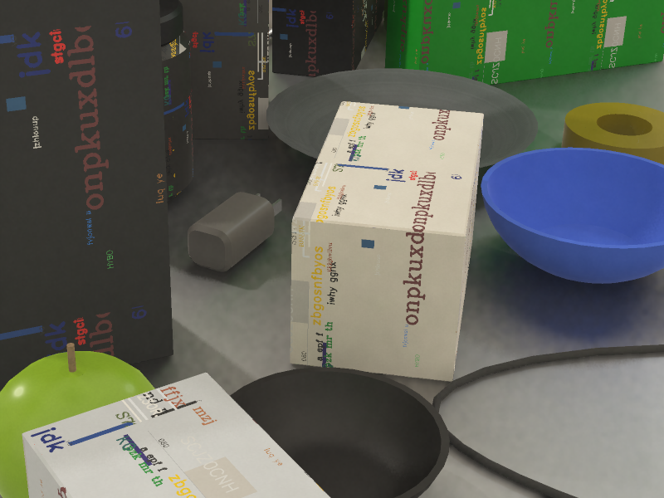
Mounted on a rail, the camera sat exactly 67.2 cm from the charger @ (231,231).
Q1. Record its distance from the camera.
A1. 67.2 cm.

